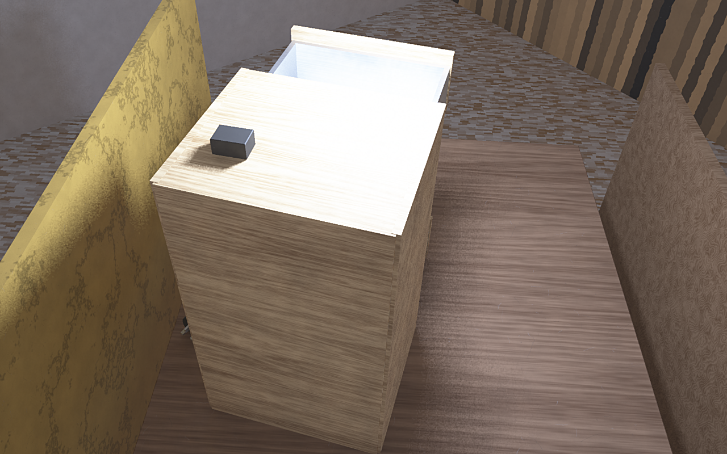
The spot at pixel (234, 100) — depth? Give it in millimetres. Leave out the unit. 840
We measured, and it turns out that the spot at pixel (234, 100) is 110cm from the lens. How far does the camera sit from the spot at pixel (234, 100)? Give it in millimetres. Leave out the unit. 1100
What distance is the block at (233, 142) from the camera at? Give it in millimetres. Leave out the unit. 968
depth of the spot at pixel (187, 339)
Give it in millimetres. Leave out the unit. 1508
